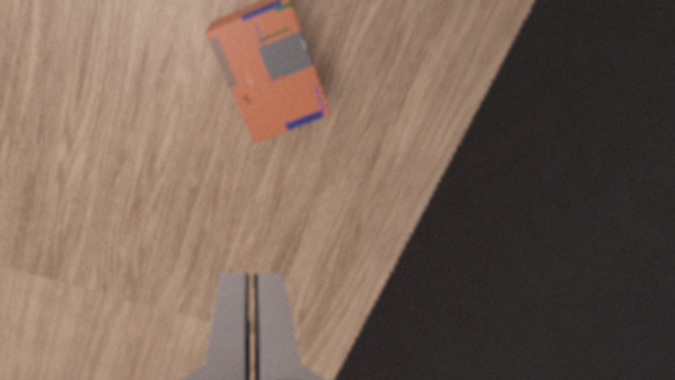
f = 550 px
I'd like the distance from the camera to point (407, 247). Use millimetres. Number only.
1324
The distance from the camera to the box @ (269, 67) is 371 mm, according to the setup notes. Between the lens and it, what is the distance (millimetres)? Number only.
371
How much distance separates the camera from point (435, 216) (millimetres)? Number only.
1263
